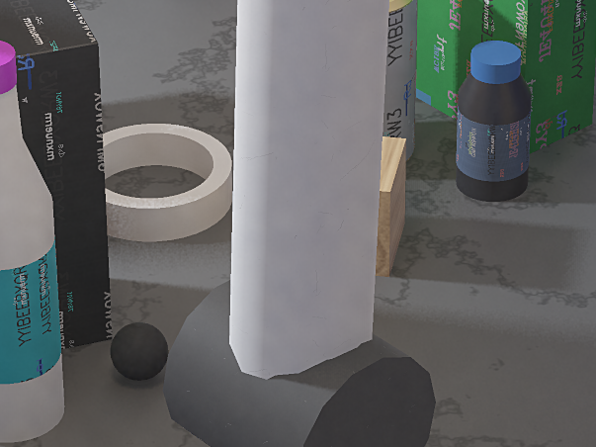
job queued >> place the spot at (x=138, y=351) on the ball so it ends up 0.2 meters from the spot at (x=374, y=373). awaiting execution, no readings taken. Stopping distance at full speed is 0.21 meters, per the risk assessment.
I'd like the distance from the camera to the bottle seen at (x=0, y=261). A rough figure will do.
1.6 meters.
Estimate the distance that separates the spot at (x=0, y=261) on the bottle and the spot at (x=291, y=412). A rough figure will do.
0.2 meters.
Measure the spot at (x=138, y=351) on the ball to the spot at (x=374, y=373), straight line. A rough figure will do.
0.3 meters.
